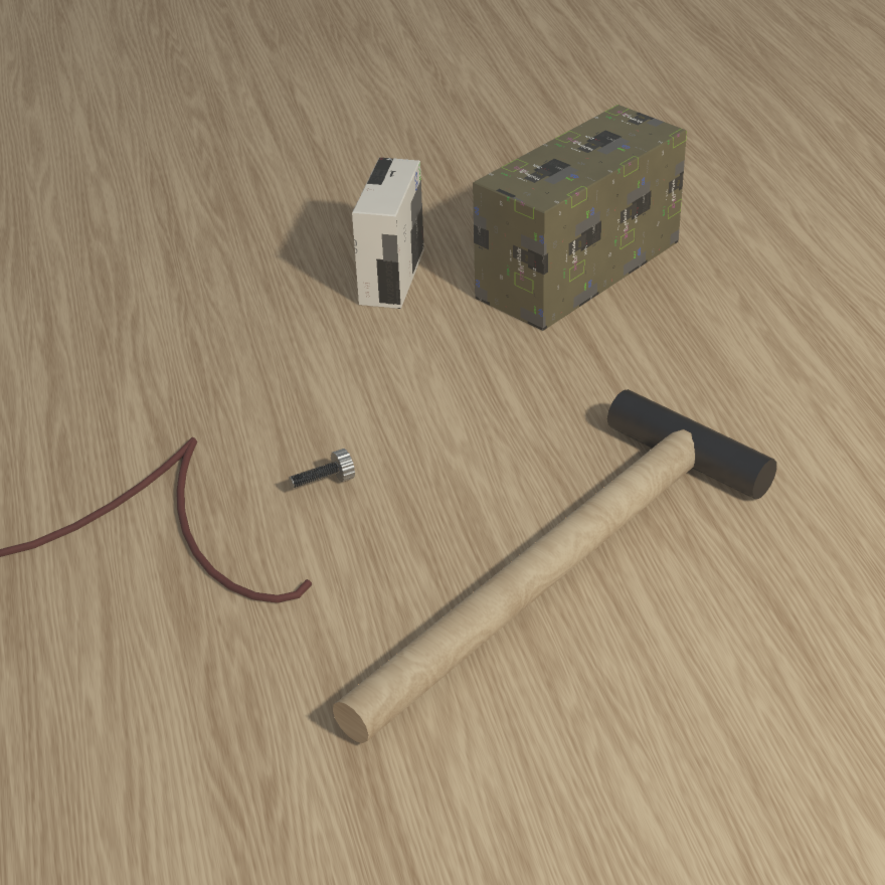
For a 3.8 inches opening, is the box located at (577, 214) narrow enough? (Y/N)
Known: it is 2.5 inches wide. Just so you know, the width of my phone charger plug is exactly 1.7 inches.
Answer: Y
